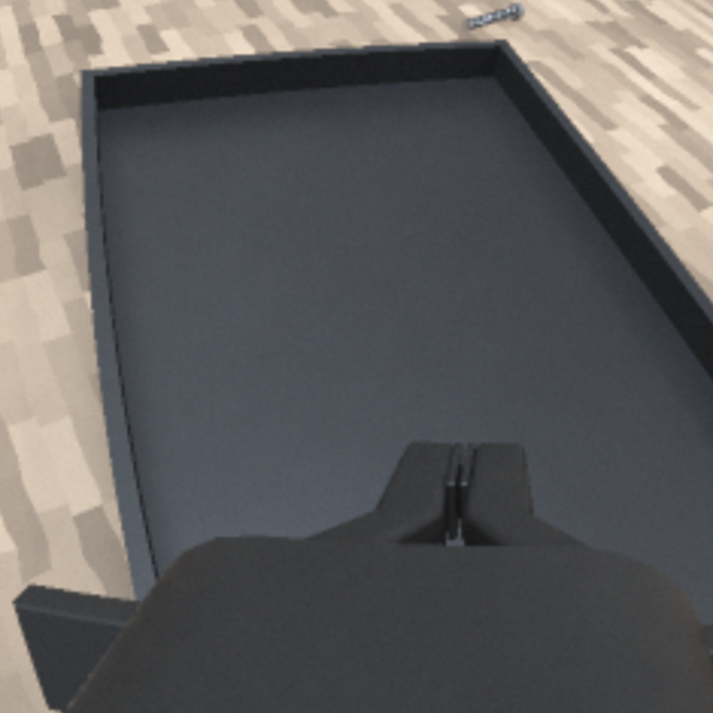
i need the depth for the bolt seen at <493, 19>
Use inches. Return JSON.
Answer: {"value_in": 15.3}
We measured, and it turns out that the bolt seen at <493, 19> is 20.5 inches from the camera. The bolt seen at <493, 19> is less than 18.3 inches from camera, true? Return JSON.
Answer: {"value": false}
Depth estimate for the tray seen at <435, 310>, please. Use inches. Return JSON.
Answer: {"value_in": 13.7}
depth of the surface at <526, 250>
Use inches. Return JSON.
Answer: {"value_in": 14.9}
